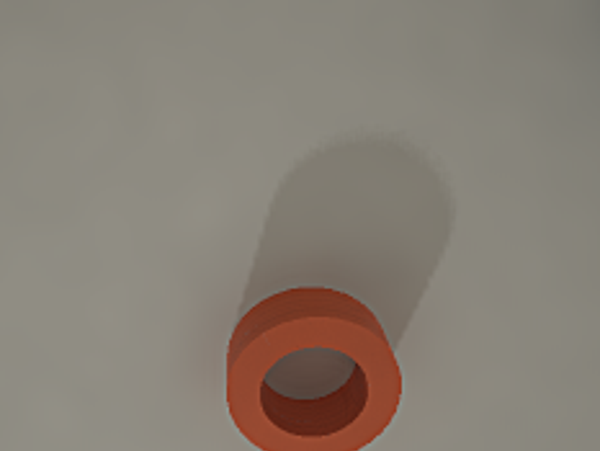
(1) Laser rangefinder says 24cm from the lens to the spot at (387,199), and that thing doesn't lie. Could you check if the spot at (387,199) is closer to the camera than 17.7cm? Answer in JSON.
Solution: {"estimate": false}
